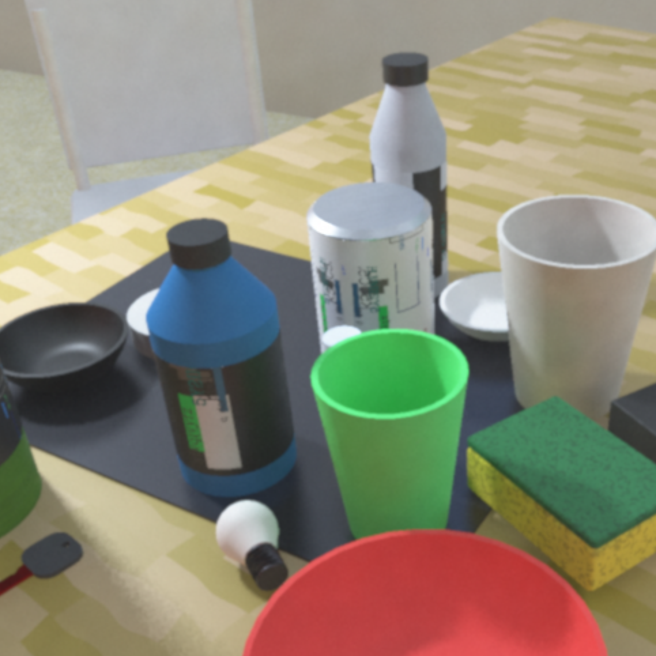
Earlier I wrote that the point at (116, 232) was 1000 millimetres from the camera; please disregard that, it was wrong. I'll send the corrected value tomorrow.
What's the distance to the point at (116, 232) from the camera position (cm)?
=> 82.5 cm
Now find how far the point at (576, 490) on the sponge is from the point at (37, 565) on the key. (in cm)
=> 27.5 cm
